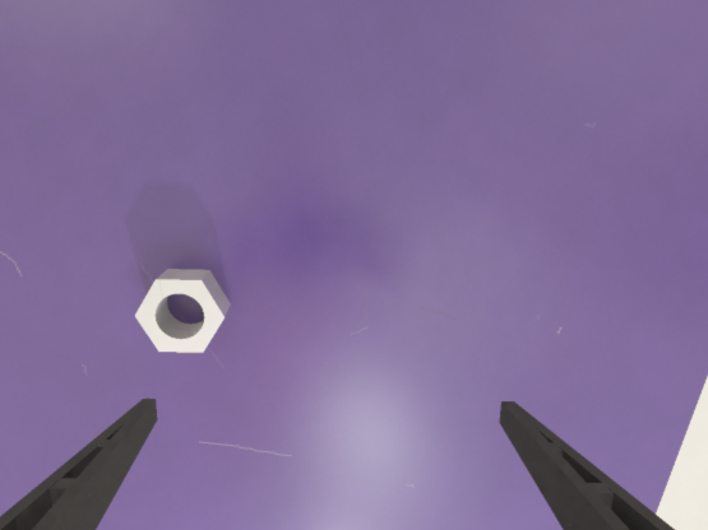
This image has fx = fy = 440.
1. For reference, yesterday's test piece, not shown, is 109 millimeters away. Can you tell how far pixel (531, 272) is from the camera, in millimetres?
~212 millimeters
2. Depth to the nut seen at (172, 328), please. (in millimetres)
~189 millimeters
